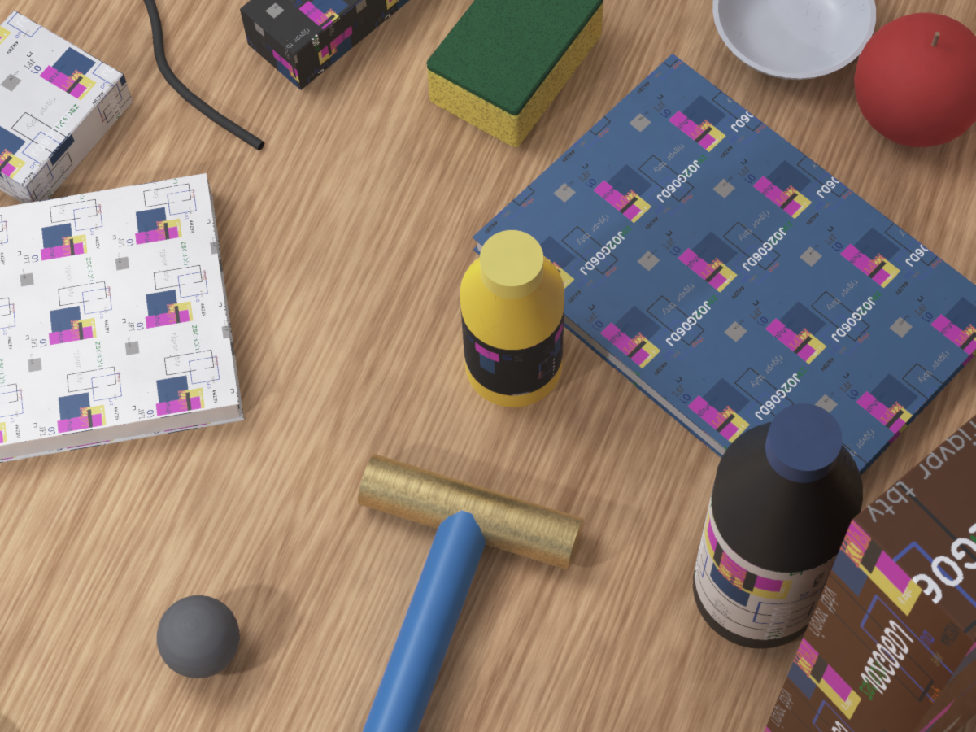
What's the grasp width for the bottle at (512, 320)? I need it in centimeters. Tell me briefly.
Approximately 4.9 cm.
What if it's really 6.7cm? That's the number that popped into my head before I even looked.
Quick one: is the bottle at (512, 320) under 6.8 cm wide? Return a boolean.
True
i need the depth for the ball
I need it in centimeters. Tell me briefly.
Somewhere near 92.9 cm.
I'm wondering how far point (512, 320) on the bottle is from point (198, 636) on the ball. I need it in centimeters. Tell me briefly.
About 21.1 cm, straight-line.
